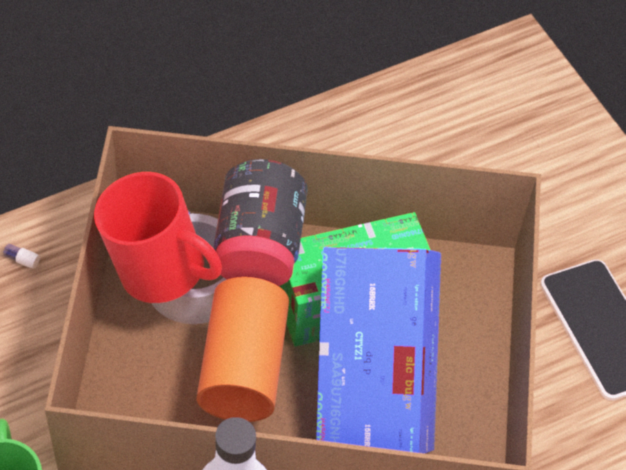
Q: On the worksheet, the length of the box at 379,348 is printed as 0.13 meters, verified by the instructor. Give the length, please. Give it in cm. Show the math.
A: Real size ≈ 13.0 cm (as stated)
So the length is 13.0 cm.
